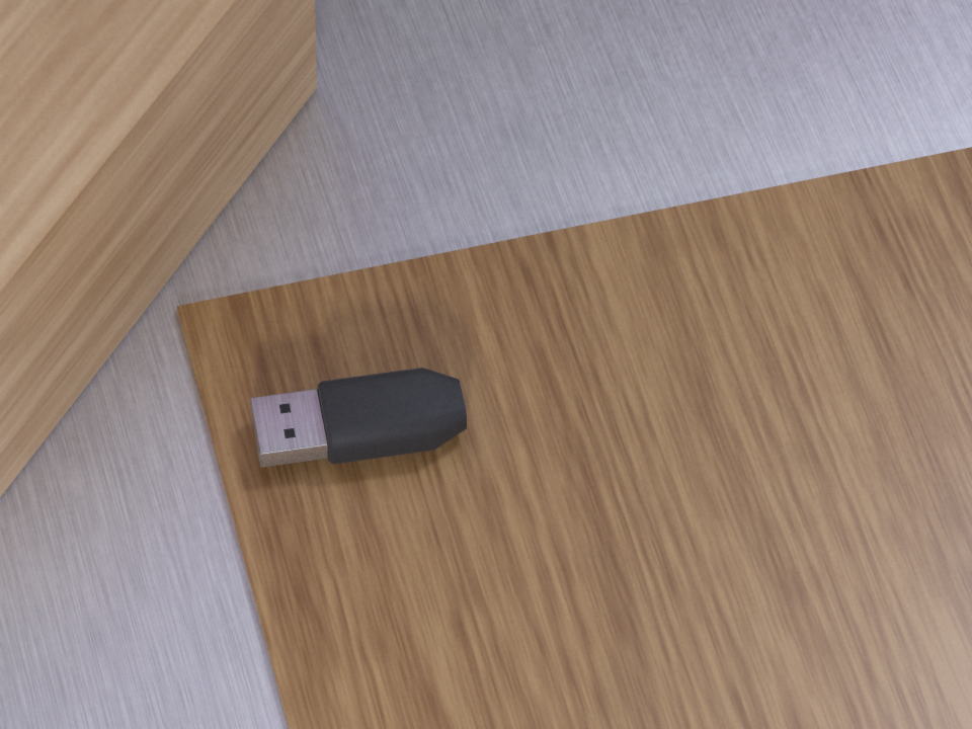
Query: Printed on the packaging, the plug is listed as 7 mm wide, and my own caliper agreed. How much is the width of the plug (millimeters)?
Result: 7 mm
